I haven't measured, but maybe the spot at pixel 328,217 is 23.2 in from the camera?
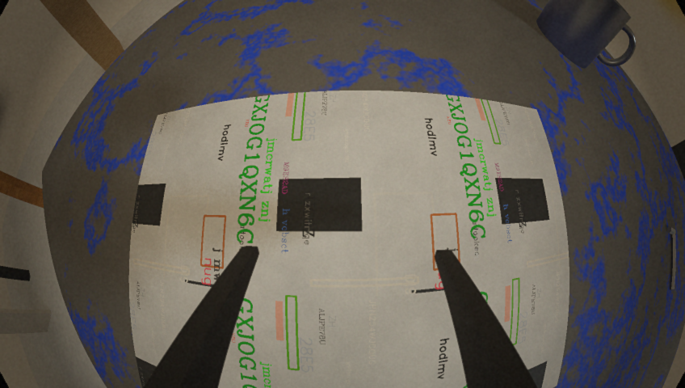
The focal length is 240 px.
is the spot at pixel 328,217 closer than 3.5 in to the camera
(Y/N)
N

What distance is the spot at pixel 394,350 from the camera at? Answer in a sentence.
Along the camera's viewing axis, the spot at pixel 394,350 is 3.9 in out.

